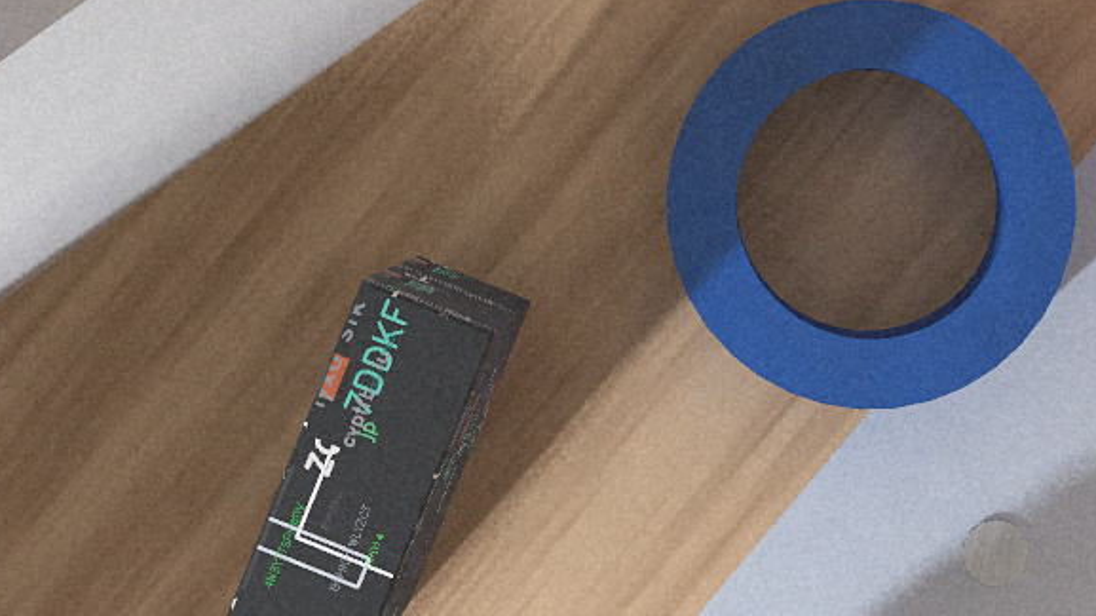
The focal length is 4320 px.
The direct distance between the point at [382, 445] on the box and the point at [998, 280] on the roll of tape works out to 21.4 cm.
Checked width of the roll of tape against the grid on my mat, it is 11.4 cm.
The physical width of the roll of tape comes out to 11.4 cm.
